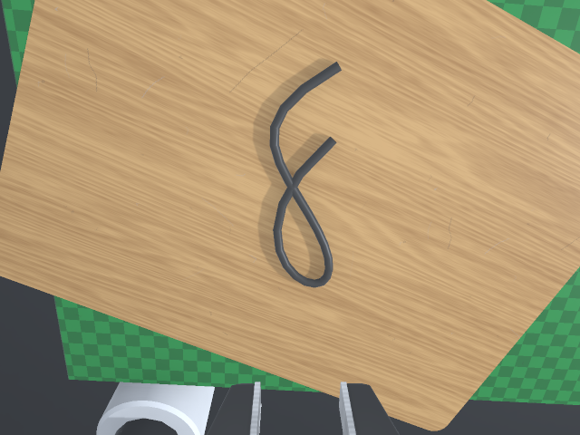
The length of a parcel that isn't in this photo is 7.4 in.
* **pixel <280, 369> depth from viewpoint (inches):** 13.2
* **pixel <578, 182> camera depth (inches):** 10.9
